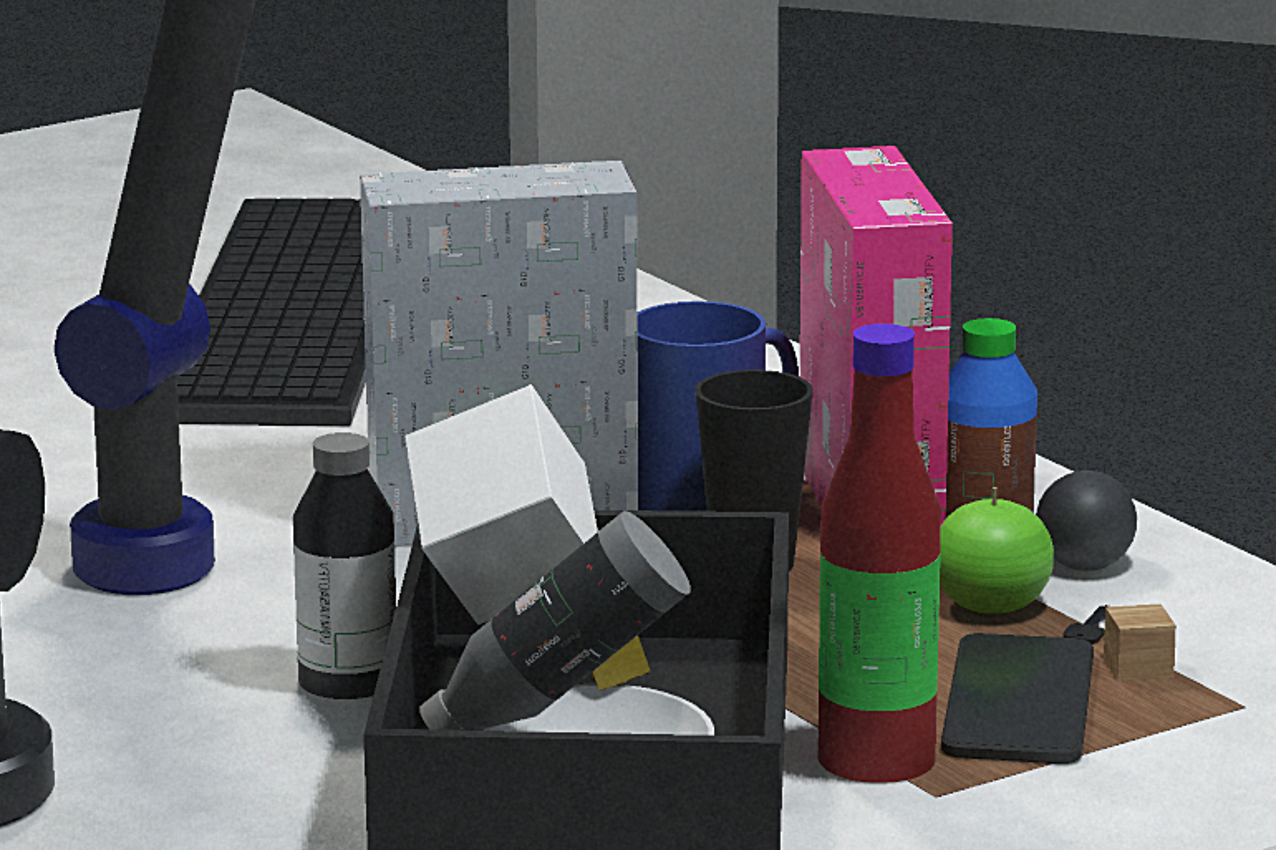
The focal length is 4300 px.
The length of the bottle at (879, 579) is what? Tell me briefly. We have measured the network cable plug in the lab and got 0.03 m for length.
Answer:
The span of the bottle at (879, 579) along its longest direction is 0.24 m.
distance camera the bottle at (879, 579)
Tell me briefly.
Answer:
The distance between the lens and the bottle at (879, 579) is 2.14 m.
